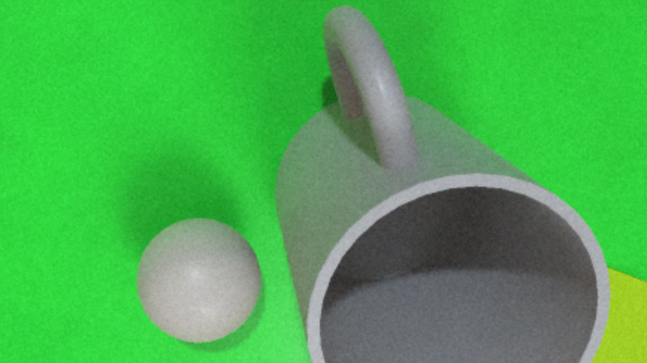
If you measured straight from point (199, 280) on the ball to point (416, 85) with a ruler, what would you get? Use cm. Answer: 10.2 centimeters.
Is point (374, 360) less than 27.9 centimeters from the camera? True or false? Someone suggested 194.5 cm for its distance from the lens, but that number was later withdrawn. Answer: True.
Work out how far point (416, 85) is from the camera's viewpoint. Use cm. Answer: 26.2 centimeters.
